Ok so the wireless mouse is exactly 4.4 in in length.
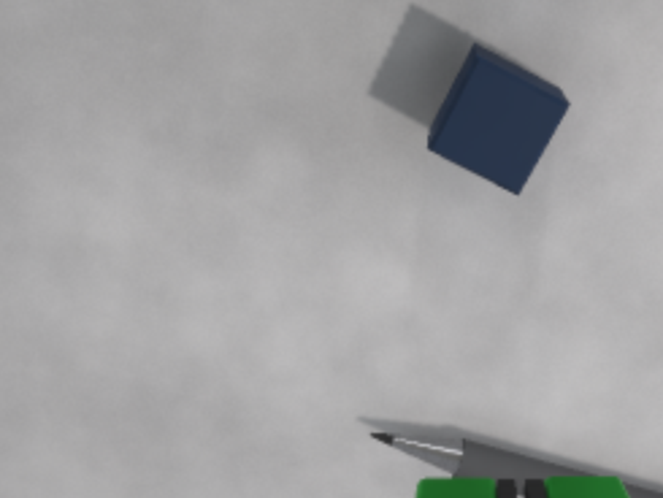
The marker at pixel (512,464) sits 12.5 in from the camera.
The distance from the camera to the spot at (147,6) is 11.6 in.
